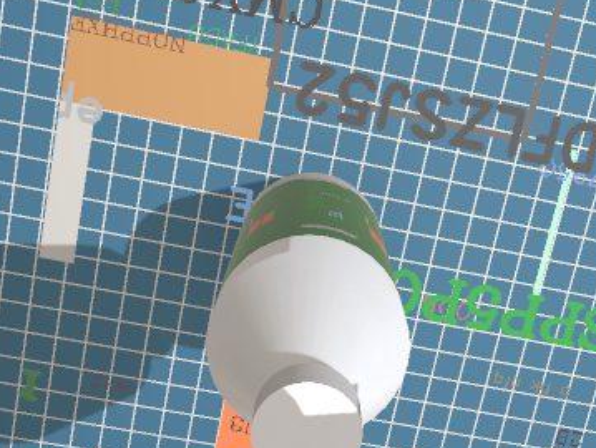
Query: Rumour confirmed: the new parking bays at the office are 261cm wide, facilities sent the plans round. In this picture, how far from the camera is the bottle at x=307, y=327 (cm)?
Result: 26 centimeters
